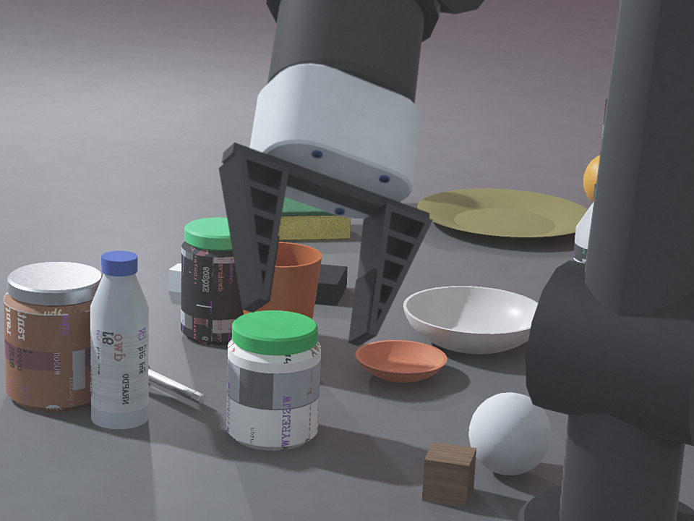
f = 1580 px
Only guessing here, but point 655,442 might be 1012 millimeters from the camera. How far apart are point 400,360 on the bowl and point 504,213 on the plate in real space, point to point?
557 millimeters.
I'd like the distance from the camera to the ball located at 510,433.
1247 millimeters.
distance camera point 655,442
1071 millimeters.
